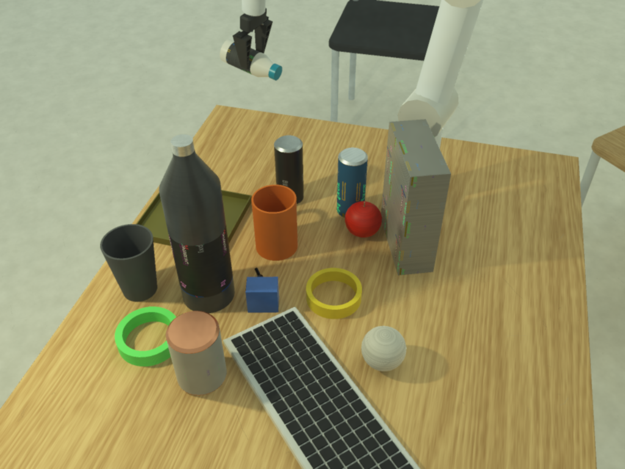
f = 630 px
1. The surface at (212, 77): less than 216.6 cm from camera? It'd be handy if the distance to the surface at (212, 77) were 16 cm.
no
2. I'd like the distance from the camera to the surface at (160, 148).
The camera is 261.7 cm from the surface at (160, 148).
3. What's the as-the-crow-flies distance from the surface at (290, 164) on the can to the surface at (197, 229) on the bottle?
The distance is about 30.4 cm.
